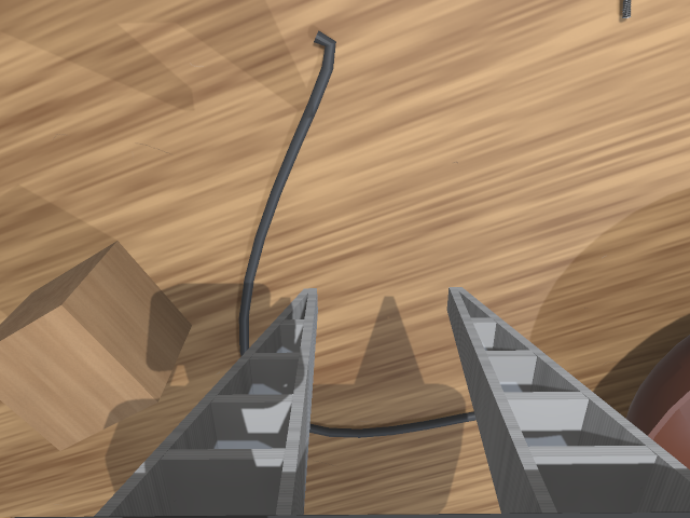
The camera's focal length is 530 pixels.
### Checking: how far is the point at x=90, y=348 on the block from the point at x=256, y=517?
That's roughly 15.7 centimetres.

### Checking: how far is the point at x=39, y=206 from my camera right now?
Approximately 22.9 centimetres.

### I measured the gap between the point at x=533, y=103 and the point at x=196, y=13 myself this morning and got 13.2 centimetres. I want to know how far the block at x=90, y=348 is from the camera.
The camera is 19.9 centimetres from the block at x=90, y=348.

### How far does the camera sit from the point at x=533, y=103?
It's 20.9 centimetres away.

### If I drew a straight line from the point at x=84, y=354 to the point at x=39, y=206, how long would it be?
I get 7.4 centimetres.

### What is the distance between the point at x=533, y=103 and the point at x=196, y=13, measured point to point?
Using the given value, 13.2 centimetres.

